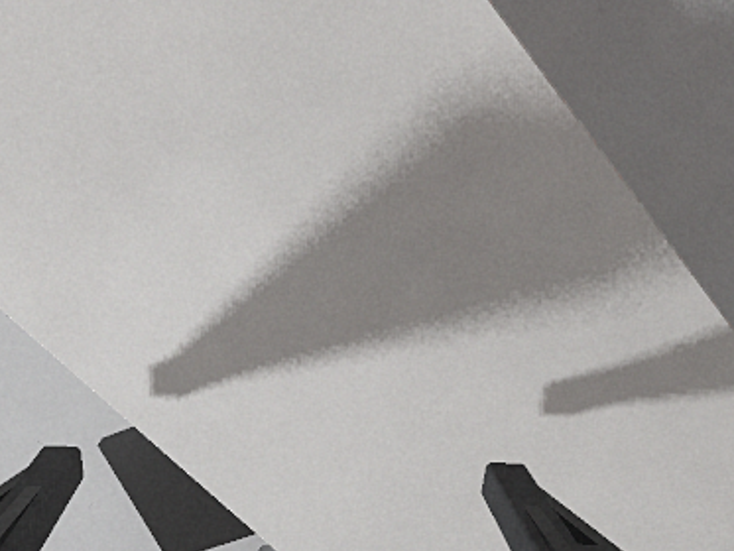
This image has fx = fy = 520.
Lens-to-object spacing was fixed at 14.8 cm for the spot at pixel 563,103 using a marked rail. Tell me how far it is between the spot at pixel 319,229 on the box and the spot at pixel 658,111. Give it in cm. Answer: It comes to 17.2 cm.
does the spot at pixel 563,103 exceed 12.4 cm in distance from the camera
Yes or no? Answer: yes
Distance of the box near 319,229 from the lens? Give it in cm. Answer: The camera is 14.8 cm from the box near 319,229.
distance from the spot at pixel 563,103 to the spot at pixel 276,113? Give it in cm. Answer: 7.5 cm
